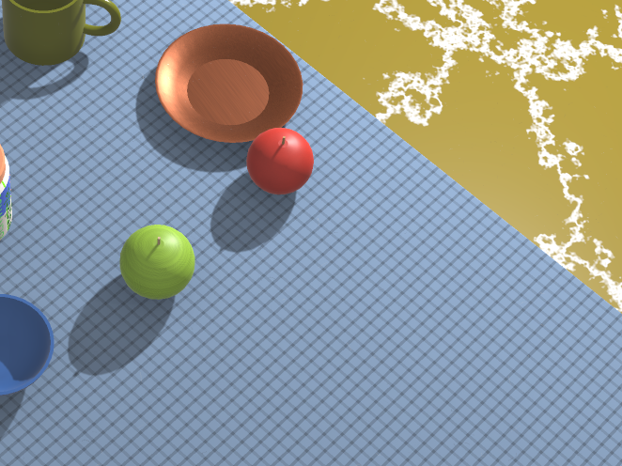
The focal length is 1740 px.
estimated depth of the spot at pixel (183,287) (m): 1.57
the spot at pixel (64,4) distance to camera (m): 1.76
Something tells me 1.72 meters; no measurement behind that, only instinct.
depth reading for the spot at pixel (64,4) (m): 1.76
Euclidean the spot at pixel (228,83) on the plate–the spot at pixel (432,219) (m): 0.25
